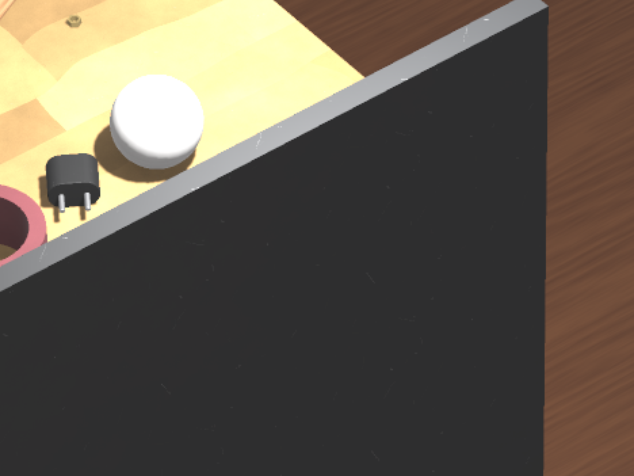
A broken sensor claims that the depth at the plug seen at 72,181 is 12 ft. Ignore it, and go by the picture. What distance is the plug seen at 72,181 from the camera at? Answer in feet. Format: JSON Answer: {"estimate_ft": 11.6}
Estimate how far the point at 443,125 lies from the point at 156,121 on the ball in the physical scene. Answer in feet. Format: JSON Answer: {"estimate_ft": 0.8}
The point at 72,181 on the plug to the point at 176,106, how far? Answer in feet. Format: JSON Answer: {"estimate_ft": 0.3}
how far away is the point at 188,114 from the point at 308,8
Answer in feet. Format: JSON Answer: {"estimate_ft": 5.2}
